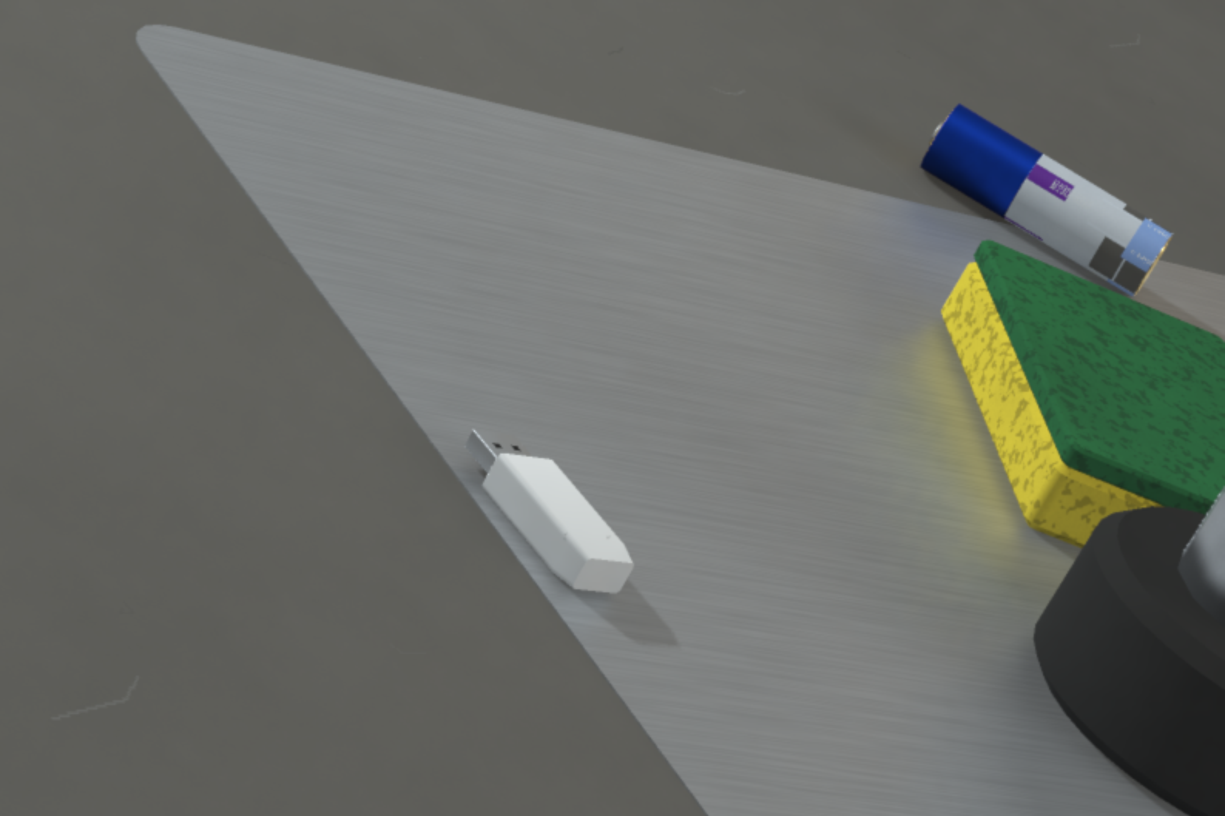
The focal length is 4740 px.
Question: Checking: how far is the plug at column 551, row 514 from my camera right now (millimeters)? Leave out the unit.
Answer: 991

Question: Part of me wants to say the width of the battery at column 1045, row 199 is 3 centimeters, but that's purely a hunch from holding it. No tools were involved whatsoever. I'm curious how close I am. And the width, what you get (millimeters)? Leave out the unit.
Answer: 20

